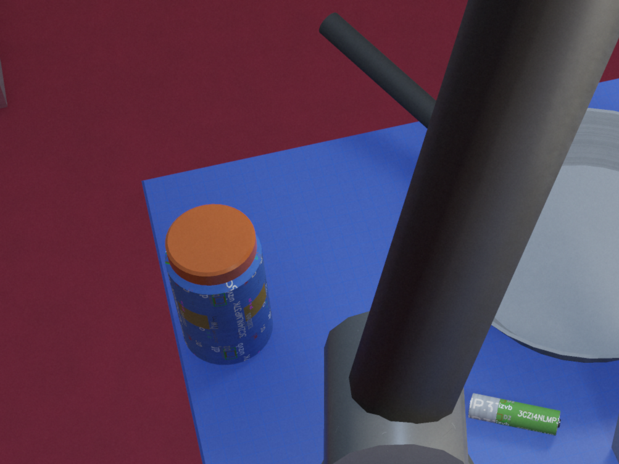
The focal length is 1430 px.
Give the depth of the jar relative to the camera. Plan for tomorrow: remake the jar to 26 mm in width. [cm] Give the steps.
Actual size ~ 6.6 cm
Edges: (173, 295), (264, 273)
Size in pixels = sqrt((264 - 173)**2 + (295 - 273)**2) = 94 px
Distance = focal length * actual size / size in pixels = 1430 * 6.6 / 94 = 100.4 cm
